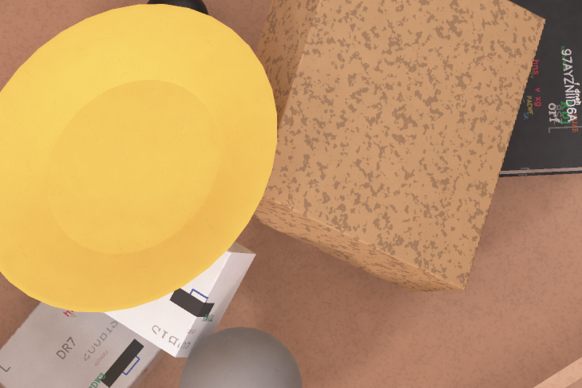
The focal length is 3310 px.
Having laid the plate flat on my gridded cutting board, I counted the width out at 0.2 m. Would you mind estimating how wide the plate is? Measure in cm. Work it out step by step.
Actual size = 20.0 cm (as stated)
There's nothing to calculate: the width is 20.0 cm.
